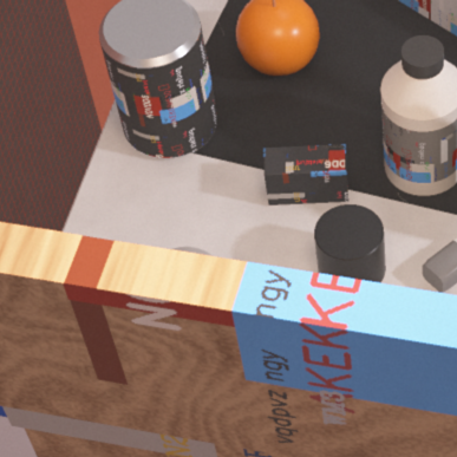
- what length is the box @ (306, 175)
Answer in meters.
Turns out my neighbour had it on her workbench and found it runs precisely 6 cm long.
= 0.06
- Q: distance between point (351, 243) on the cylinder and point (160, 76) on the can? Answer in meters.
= 0.183
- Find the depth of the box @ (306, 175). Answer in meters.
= 1.148
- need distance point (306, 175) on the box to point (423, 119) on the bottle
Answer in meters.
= 0.1
